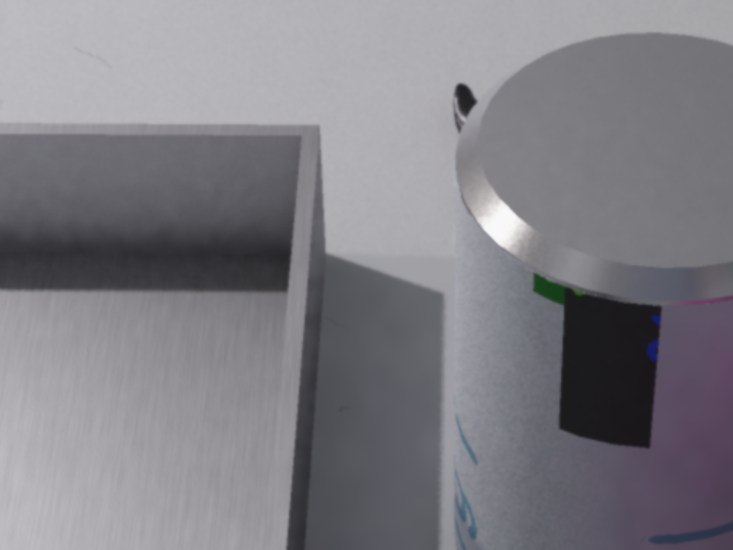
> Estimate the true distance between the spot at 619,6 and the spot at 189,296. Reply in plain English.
The direct distance between the spot at 619,6 and the spot at 189,296 works out to 15.8 cm.
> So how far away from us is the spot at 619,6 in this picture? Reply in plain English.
The distance between the lens and the spot at 619,6 is 64 cm.
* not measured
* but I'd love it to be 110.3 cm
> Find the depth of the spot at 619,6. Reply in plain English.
Relative to the camera, the spot at 619,6 sits at a depth of 64 cm.
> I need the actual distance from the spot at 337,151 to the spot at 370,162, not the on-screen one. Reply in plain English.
Measured point to point, the spot at 337,151 and the spot at 370,162 are 0.9 cm apart.
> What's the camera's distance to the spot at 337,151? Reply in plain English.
The camera sees the spot at 337,151 at a depth of 59.8 cm.
